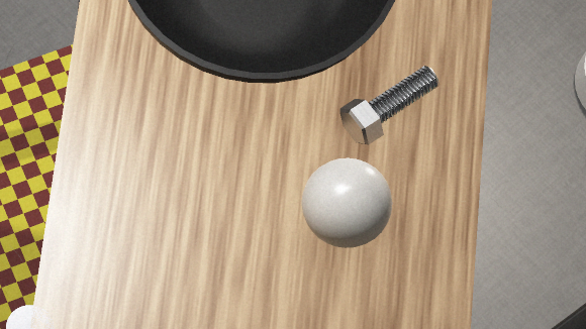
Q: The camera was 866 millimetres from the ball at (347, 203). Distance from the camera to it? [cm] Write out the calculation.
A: Depth = 86.6 cm (as stated)
So the depth is 86.6 cm.
